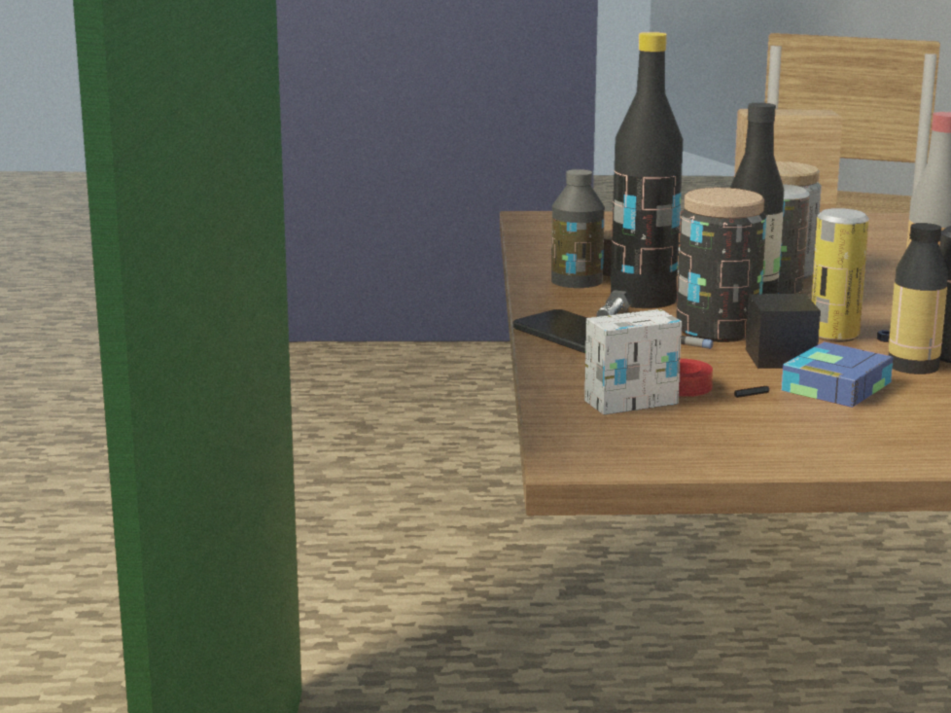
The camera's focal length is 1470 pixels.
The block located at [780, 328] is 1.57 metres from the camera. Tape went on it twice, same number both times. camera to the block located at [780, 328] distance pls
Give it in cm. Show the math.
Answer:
Depth = 157.0 cm (as stated)
There's nothing to calculate: the depth is 157.0 cm.
